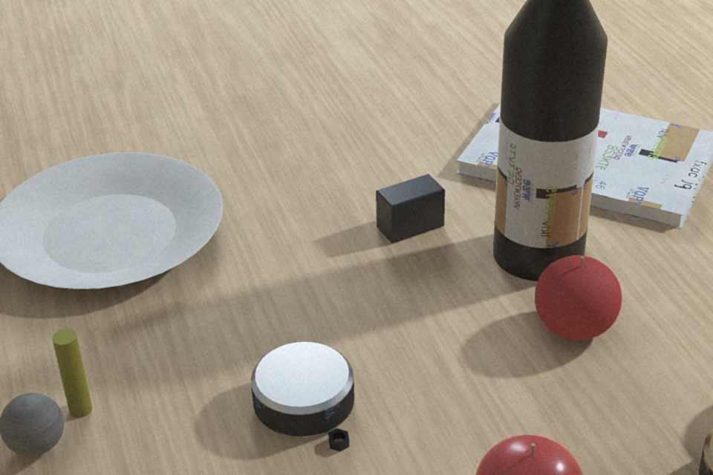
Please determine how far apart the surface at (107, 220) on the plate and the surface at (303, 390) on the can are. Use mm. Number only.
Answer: 355
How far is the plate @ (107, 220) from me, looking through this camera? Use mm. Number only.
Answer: 1243
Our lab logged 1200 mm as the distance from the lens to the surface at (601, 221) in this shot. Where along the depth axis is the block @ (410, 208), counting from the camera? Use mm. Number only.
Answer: 1165
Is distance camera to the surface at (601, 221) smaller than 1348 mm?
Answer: Yes.
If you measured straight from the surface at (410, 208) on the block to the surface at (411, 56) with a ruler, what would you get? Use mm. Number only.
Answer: 366
